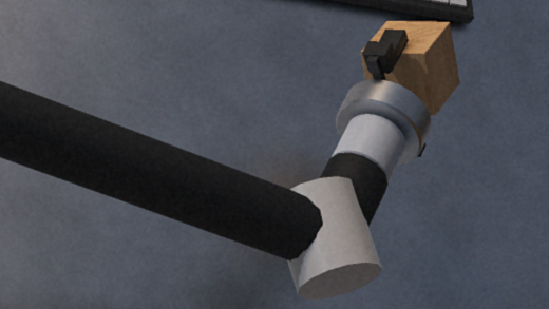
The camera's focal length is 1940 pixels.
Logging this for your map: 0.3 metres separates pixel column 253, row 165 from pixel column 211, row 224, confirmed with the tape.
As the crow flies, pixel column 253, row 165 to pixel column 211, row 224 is 0.3 metres.
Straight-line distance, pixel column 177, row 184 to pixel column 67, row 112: 0.12 metres.
